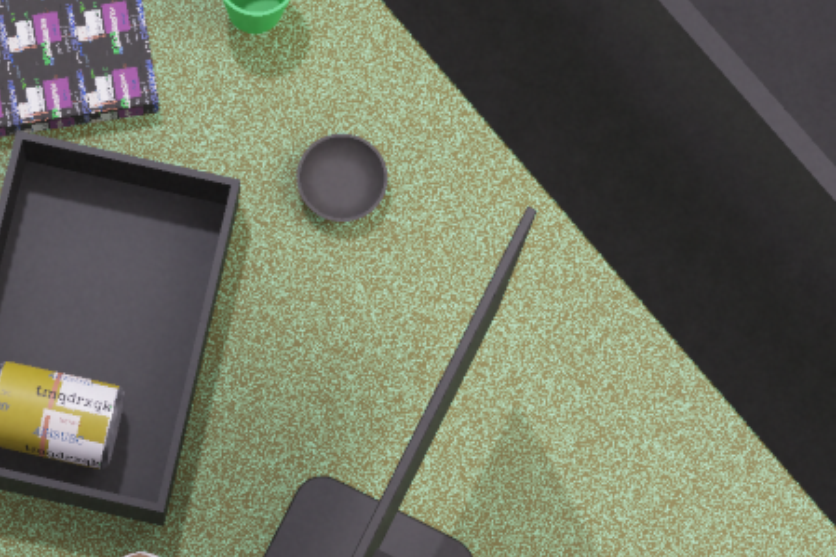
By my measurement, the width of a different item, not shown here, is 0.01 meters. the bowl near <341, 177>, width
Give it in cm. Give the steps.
Distance from the camera ≈ 306.8 cm
Edges: (296, 177), (386, 177)
Size in the image = 386 - 296 = 90 px
Focal length ≈ 3450 px
Actual size = distance from the camera * size in the image / focal length = 306.8 * 90 / 3450 = 8.0 cm
